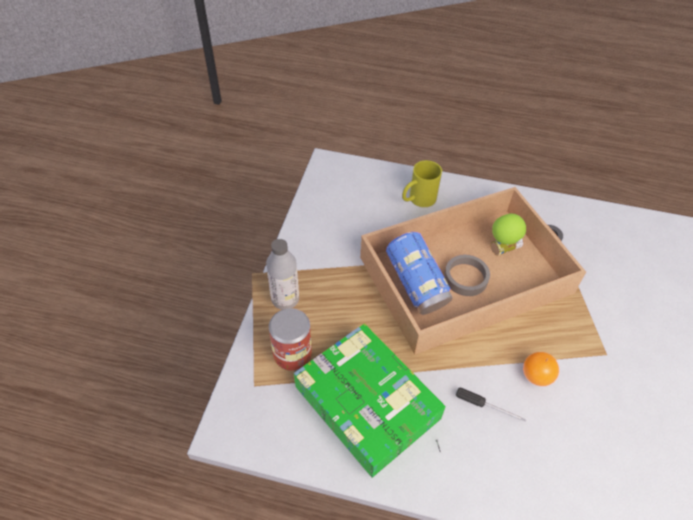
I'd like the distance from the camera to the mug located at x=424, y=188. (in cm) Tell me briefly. 135.6 centimeters from the camera.
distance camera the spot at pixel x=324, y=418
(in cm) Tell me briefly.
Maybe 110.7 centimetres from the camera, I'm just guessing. 106.2 centimeters.
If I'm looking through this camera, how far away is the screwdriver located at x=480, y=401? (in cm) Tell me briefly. 108.6 centimeters.
